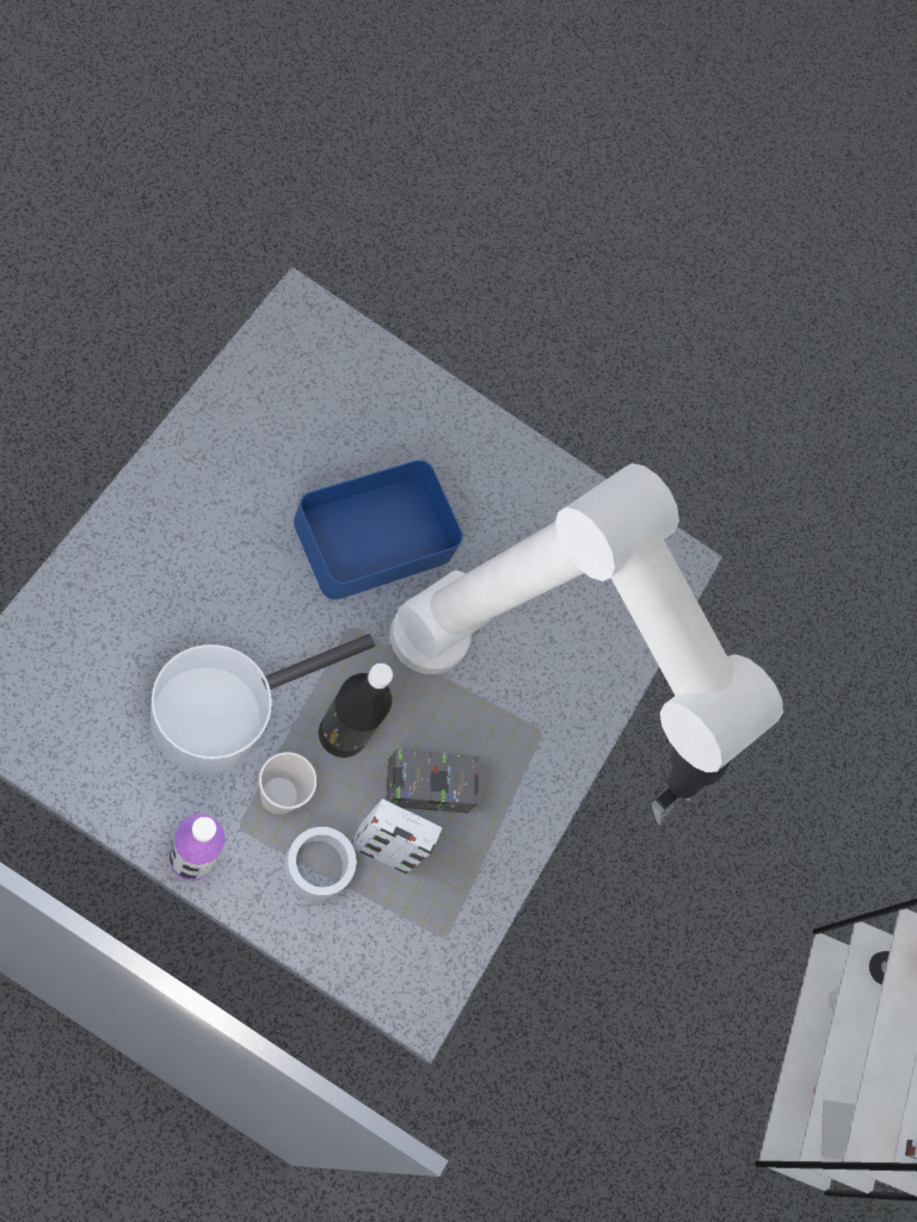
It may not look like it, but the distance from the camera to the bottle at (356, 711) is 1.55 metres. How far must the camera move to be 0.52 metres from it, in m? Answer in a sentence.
Going by the figure you gave, it's 1.03 metres.
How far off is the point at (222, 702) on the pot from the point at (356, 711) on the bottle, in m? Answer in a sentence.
I get 0.21 metres.
